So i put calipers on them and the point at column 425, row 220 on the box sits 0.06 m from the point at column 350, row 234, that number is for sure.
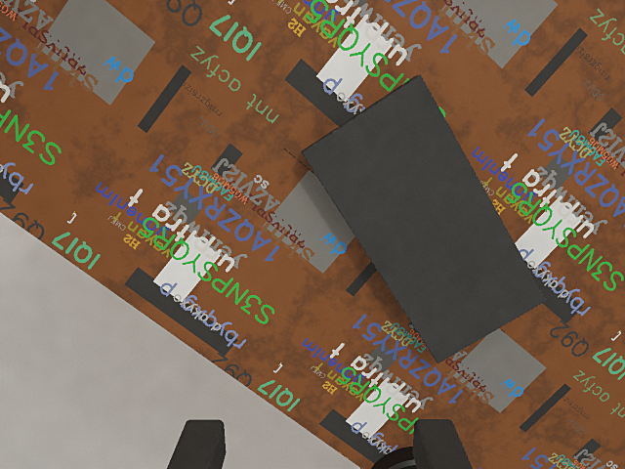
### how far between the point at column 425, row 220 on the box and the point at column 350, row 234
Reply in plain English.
0.06 m

